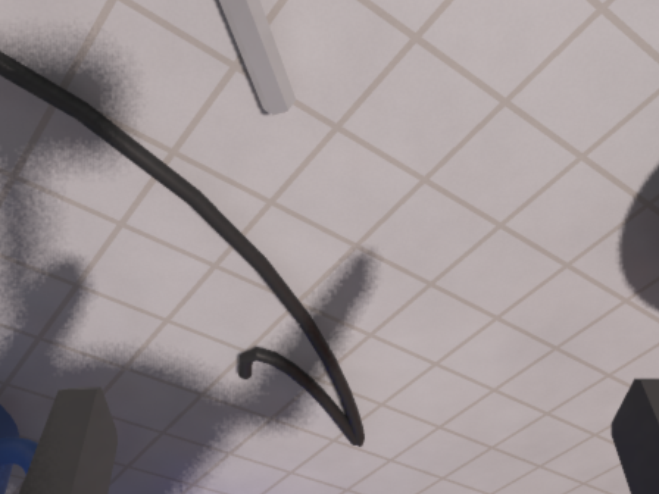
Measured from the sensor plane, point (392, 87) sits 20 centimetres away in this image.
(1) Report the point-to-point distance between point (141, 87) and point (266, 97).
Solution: 3.5 centimetres
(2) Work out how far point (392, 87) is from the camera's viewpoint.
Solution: The camera is 20 centimetres from point (392, 87).
